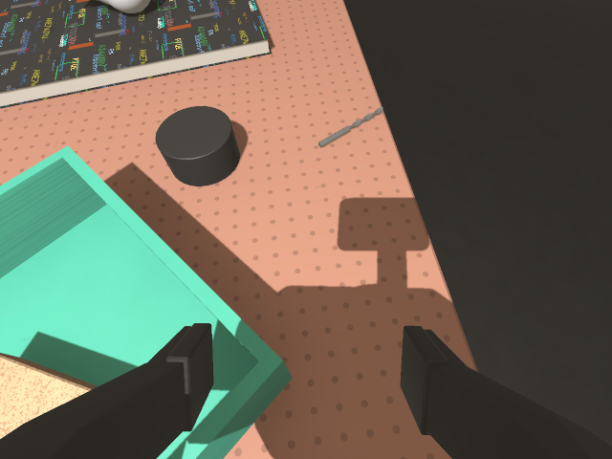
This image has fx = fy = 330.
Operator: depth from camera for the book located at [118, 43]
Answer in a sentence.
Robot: Along the camera's viewing axis, the book located at [118, 43] is 286 millimeters out.
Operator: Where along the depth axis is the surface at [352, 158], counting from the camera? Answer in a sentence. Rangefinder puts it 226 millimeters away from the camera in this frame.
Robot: The camera sees the surface at [352, 158] at a depth of 226 millimeters.
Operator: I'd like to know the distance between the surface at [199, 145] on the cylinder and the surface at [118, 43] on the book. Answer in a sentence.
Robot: The direct distance between the surface at [199, 145] on the cylinder and the surface at [118, 43] on the book works out to 168 millimeters.
